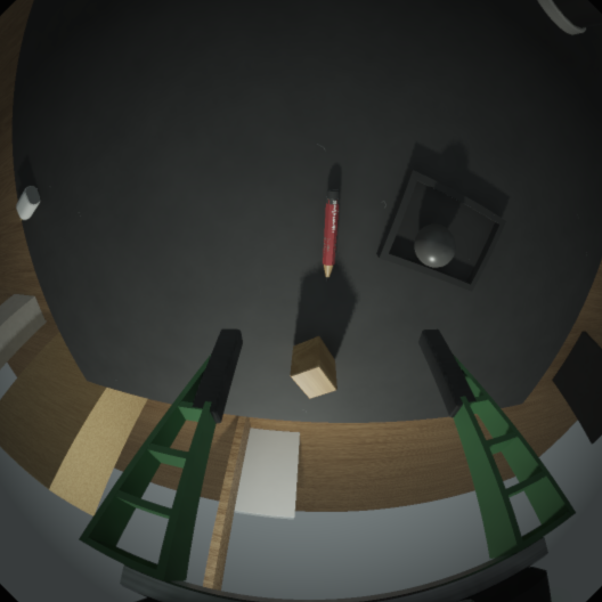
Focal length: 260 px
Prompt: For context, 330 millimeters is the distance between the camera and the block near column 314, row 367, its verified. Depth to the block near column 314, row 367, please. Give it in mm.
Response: 330 millimeters

